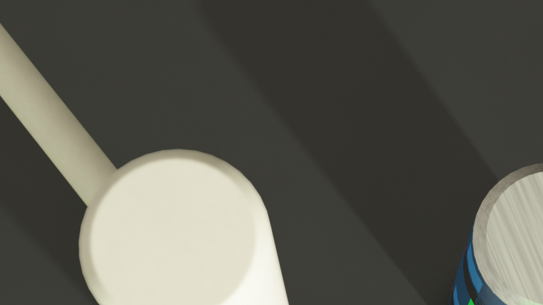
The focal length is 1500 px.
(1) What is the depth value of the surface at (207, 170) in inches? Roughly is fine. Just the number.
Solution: 8
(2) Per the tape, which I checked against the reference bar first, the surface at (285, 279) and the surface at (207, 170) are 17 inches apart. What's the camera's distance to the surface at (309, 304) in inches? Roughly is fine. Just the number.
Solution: 26
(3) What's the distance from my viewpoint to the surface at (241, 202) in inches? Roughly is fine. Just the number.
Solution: 9
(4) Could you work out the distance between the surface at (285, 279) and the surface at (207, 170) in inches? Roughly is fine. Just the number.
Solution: 17
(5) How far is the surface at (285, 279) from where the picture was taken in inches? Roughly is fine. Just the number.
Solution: 26
